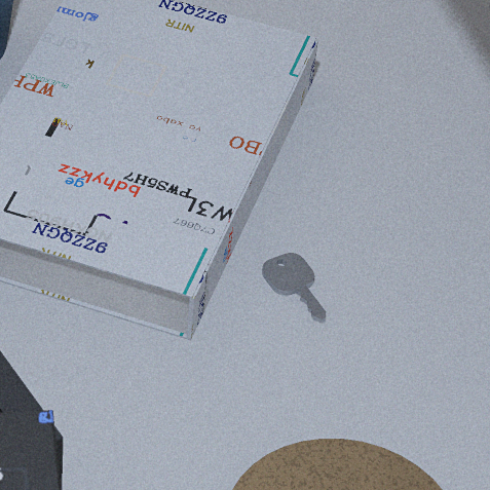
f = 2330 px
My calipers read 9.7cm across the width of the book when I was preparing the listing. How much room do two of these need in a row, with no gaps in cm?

Going by the figure you gave, it's 19.4cm.

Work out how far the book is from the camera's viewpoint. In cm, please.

The camera is 81cm from the book.

